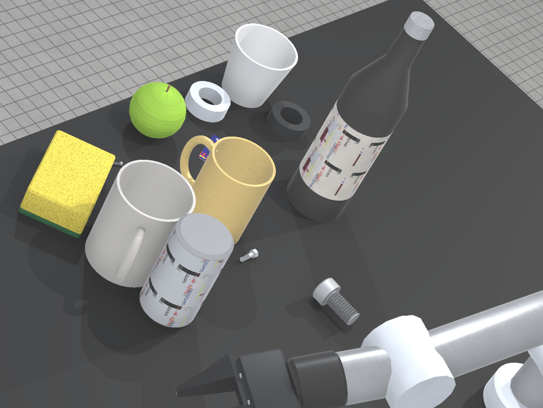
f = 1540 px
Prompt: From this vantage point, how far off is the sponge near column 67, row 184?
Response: 1.71 m.

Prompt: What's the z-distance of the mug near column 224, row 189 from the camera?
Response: 1.73 m.

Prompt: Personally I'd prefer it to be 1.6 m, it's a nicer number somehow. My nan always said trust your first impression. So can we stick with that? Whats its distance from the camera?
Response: 1.73 m.

